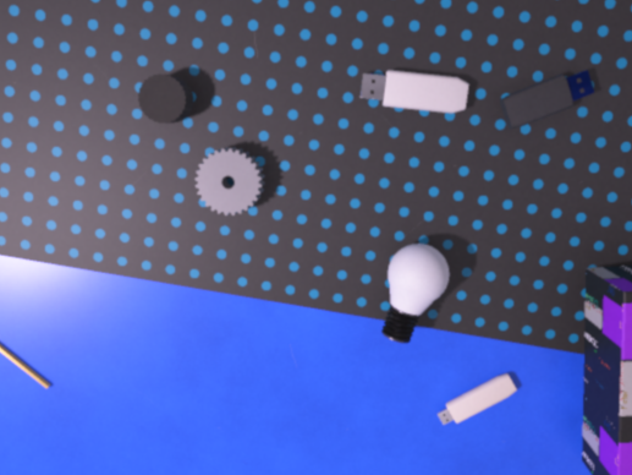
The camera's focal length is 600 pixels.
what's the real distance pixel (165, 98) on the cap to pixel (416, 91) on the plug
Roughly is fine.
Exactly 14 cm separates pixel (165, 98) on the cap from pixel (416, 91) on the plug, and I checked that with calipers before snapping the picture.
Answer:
It's 14 cm.
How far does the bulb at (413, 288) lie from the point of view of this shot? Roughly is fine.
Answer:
Depth: 34 cm.
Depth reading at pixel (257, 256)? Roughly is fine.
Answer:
The camera is 37 cm from pixel (257, 256).
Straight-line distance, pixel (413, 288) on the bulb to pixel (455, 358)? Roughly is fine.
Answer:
It comes to 7 cm.
